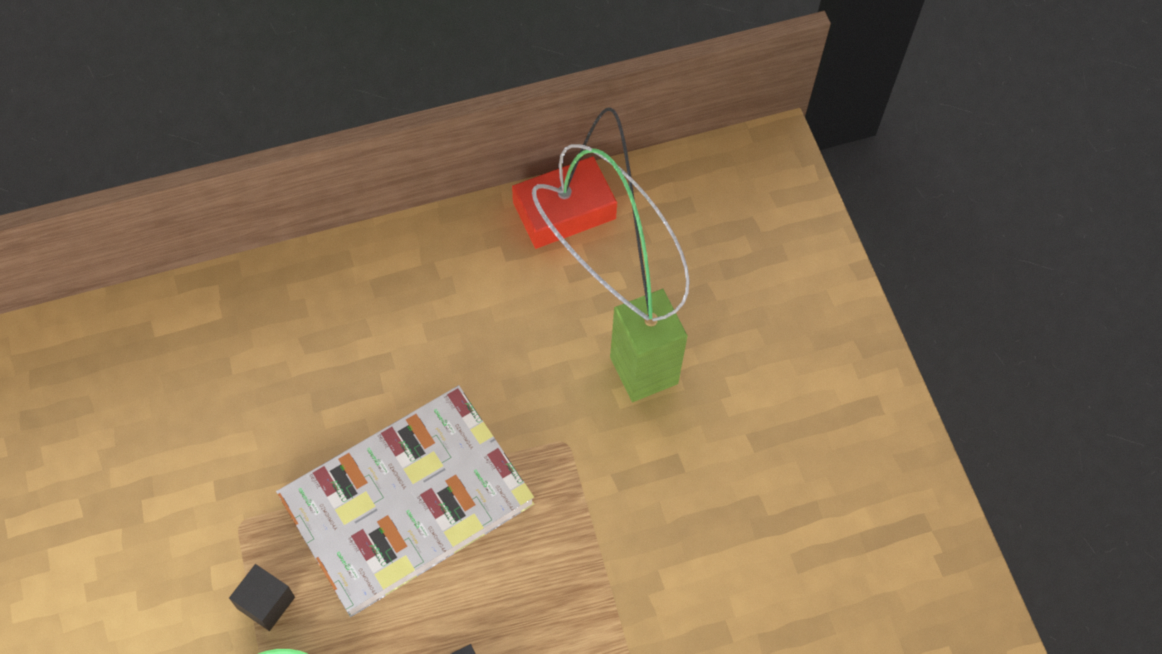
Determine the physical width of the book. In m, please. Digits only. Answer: 0.17
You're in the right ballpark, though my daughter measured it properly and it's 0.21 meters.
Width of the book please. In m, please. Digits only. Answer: 0.21
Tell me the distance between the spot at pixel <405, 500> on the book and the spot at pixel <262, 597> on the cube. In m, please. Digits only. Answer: 0.23
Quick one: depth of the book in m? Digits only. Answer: 2.02
